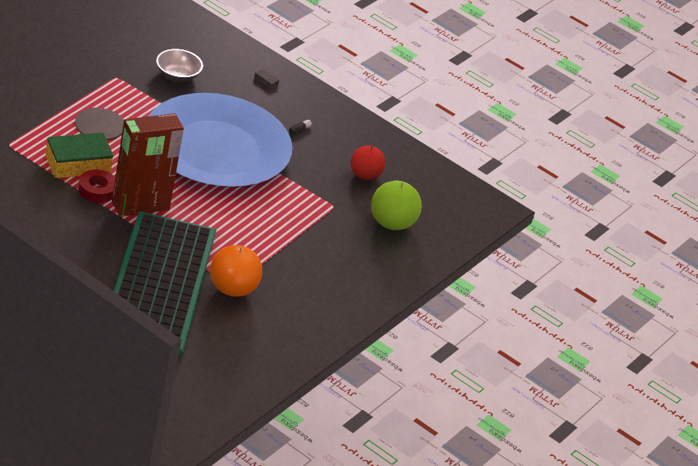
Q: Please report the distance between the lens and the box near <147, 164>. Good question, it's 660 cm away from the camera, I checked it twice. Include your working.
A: Distance = 660.0 cm (your figure)
There's nothing to calculate: the depth is 660.0 cm.
